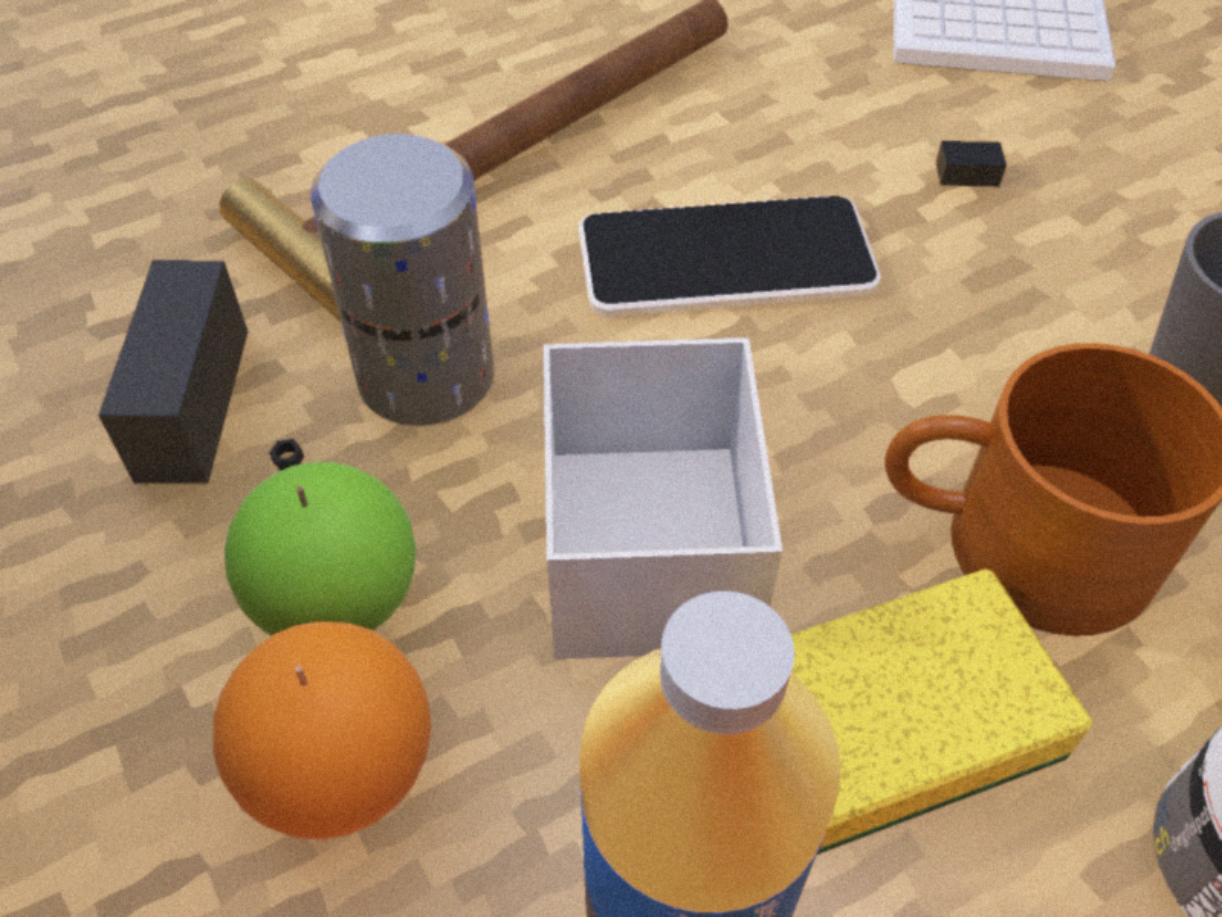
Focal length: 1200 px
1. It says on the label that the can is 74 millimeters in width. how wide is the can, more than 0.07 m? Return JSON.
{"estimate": true}
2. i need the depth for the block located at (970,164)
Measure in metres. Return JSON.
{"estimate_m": 0.776}
